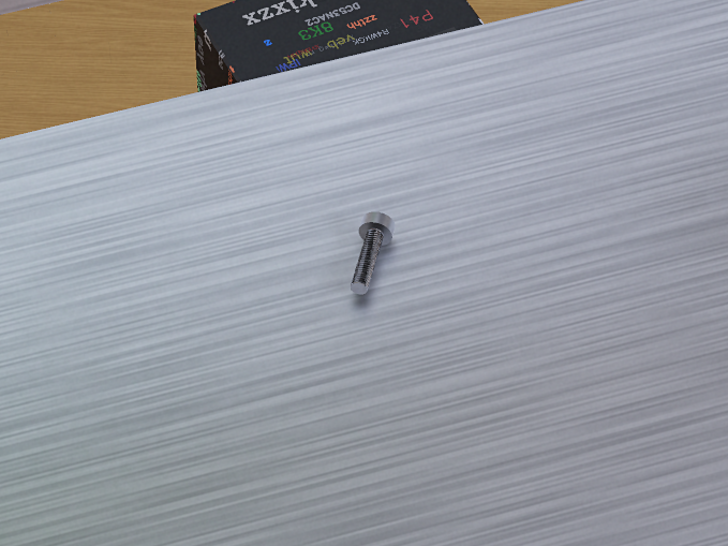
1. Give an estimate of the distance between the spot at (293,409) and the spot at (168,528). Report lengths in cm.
4 cm
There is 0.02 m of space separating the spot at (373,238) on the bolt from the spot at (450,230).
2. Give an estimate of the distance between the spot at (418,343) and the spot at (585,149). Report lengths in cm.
7.1 cm
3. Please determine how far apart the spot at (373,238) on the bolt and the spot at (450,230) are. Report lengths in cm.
2 cm
